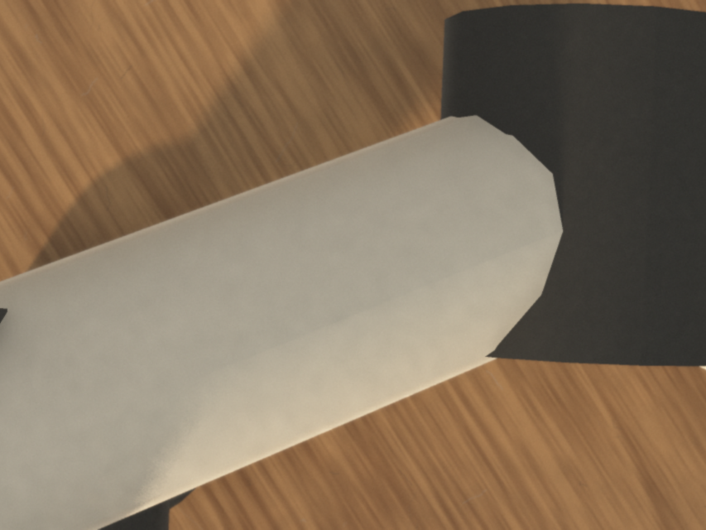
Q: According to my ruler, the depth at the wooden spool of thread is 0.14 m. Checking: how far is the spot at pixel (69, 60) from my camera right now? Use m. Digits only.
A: 0.841
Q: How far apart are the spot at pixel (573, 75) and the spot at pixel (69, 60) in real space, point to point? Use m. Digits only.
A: 0.39
